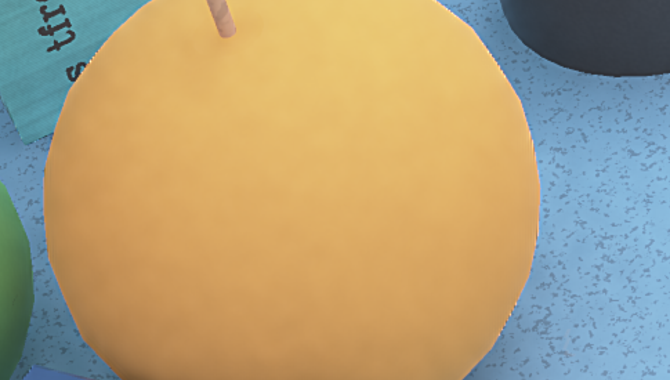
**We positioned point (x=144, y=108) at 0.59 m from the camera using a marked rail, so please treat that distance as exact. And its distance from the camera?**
0.59 m.

